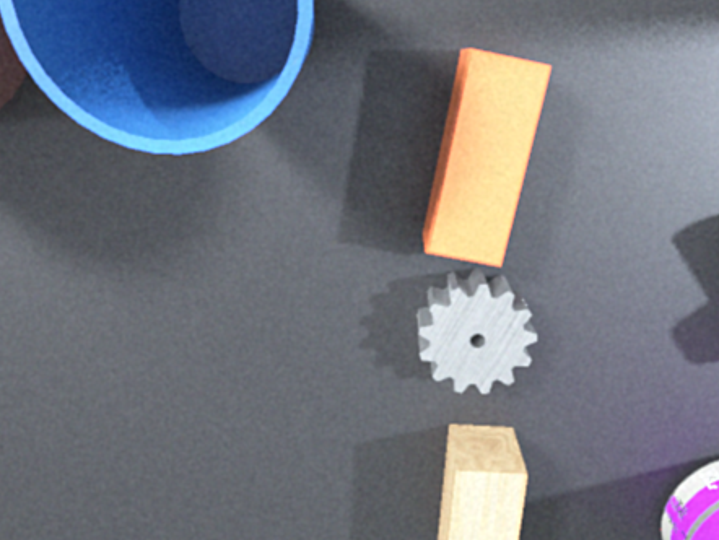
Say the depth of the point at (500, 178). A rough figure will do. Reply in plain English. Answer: The z-distance from the camera to the point at (500, 178) is 23 cm.
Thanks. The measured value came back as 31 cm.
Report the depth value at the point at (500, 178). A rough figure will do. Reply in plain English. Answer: Relative to the camera, the point at (500, 178) sits at a depth of 31 cm.
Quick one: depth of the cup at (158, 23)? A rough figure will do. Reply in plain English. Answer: In camera coordinates, the cup at (158, 23) has a depth of 31 cm.
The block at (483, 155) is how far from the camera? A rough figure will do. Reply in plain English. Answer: The camera is separated from the block at (483, 155) by 31 cm.
